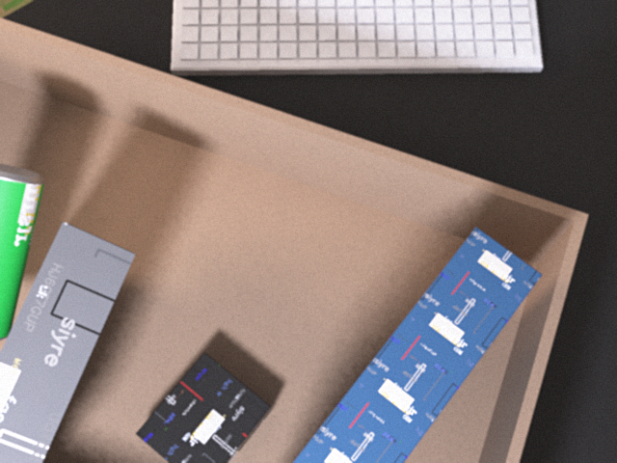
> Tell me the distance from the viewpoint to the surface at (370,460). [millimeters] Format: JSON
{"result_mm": 555}
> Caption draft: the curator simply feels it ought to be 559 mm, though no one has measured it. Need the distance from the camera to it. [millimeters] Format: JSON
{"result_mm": 555}
